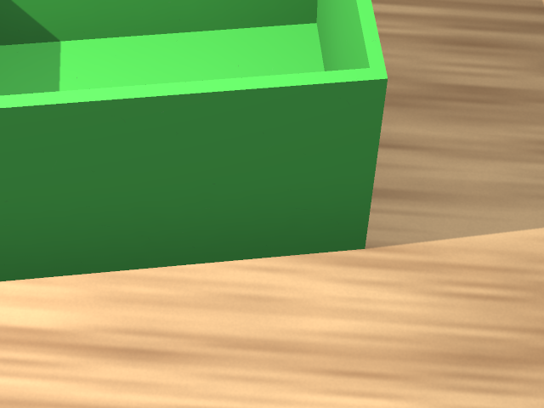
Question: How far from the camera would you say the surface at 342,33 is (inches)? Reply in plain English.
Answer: The distance from the camera to the surface at 342,33 is 10.1 inches.

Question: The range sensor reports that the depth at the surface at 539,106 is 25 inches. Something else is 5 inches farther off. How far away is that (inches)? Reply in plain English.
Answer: That would be 30 inches.

